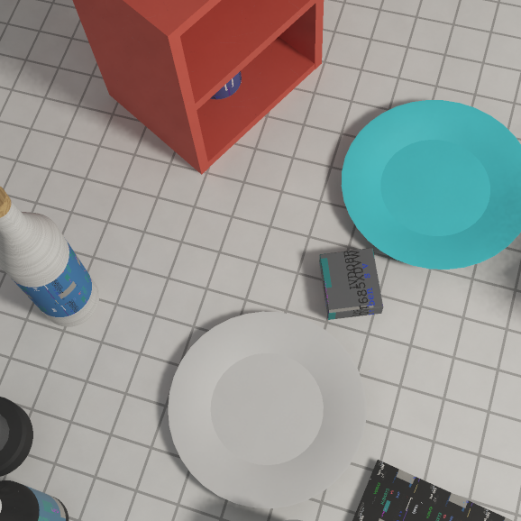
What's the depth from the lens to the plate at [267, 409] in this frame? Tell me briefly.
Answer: Close to 101 cm.
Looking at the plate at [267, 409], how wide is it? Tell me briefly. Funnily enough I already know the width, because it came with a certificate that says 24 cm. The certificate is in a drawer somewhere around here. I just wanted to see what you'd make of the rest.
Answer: 24 cm wide.
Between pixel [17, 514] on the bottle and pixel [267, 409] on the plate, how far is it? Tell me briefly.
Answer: Straight line: 33 cm.
